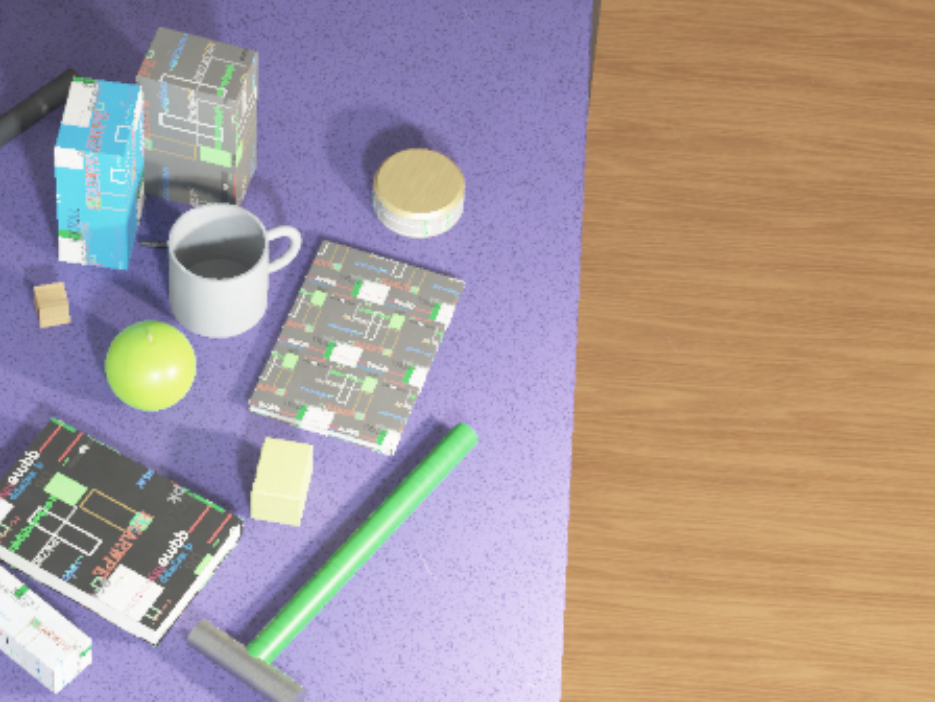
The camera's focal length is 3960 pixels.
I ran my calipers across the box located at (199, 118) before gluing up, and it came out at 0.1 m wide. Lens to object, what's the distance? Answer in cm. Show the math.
True span = 10.0 cm (your figure)
Edge pixels: (142, 116), (254, 118)
Apparent span = sqrt((254 - 142)**2 + (118 - 116)**2) = 112 px
Depth = focal length * true span / apparent span = 3960 * 10.0 / 112 = 353.6 cm
